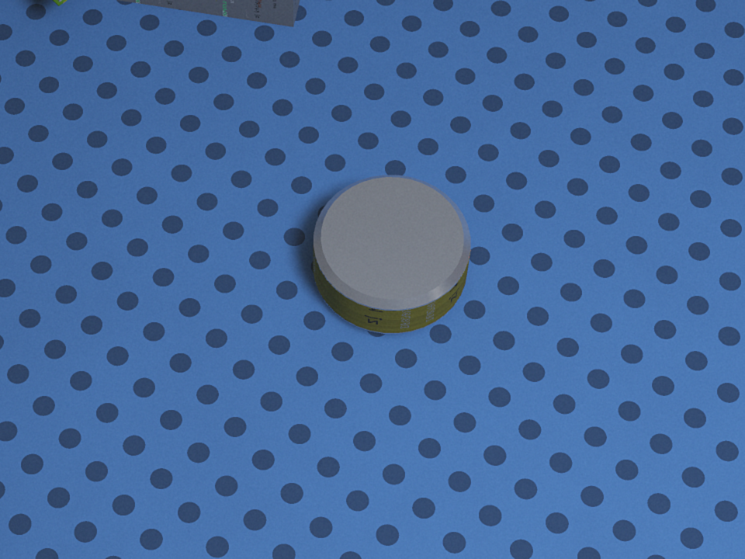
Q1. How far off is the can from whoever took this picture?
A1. About 1106 mm.

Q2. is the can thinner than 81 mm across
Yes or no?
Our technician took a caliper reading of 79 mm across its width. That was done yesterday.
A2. Yes.

